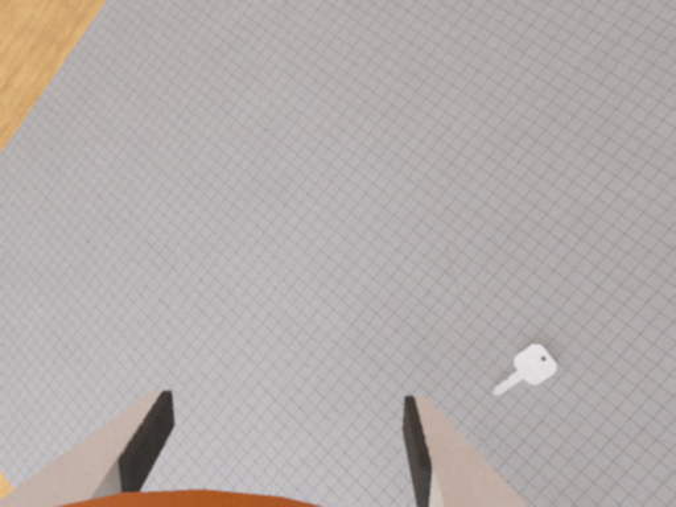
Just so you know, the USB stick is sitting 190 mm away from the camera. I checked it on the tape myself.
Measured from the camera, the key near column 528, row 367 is 337 mm away.
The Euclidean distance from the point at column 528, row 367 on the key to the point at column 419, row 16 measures 278 mm.
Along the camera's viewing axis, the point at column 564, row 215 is 343 mm out.
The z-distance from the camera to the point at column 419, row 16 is 386 mm.
